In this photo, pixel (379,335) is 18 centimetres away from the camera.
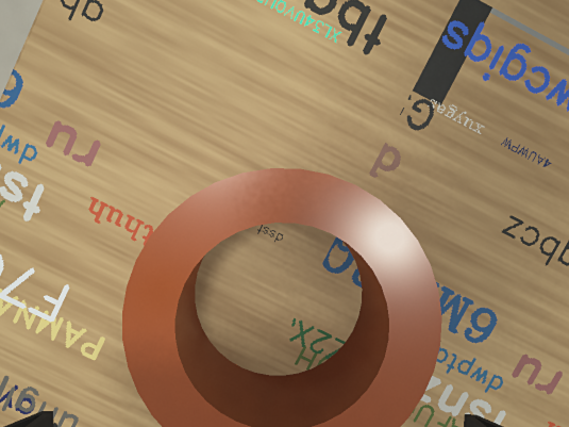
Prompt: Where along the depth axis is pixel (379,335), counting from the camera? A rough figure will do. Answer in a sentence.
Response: It's 18 centimetres.

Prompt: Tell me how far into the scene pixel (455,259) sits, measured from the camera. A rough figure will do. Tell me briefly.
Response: 22 centimetres from the camera.

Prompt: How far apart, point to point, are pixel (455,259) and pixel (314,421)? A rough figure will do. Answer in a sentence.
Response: It comes to 10 centimetres.

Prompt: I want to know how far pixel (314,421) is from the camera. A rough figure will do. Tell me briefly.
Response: 17 centimetres from the camera.

